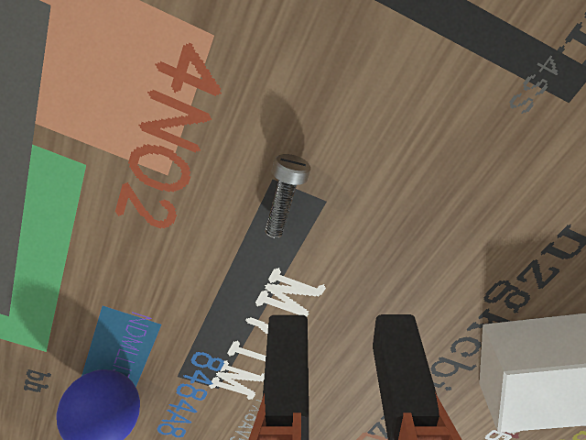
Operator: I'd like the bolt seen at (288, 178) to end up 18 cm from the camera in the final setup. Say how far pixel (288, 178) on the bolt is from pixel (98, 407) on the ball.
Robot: 16 cm.
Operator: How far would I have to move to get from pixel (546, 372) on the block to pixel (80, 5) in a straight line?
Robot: 25 cm.
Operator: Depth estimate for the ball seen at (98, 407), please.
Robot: 23 cm.
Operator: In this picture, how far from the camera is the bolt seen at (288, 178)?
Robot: 17 cm.
